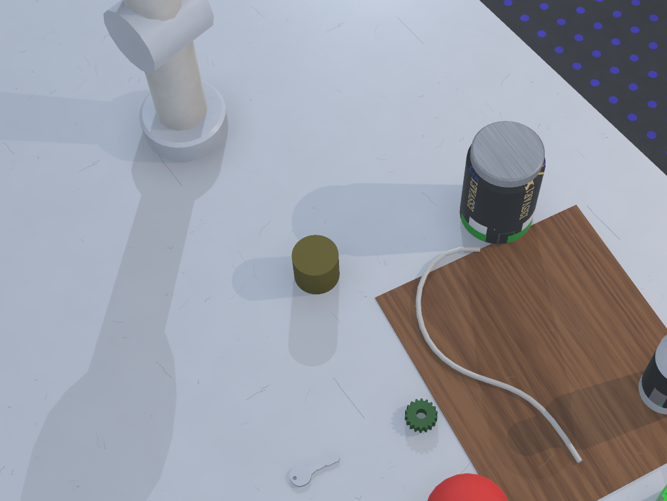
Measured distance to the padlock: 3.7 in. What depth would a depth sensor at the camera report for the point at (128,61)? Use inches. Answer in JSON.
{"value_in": 52}

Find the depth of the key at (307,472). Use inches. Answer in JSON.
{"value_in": 41.3}

